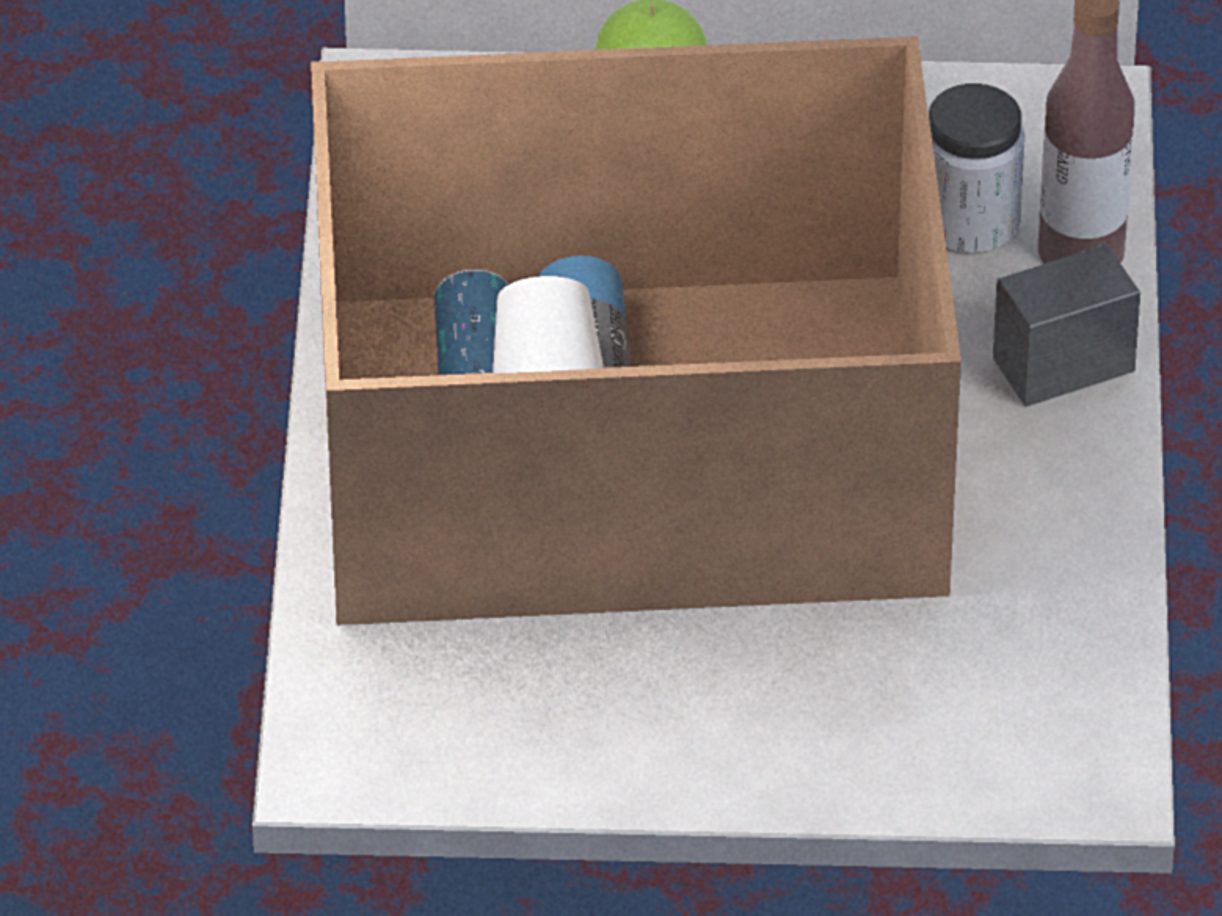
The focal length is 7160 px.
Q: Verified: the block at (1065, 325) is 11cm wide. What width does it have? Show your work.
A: Physical span = 11.0 cm (given)
No estimate is needed, so the answer is 11.0 cm.
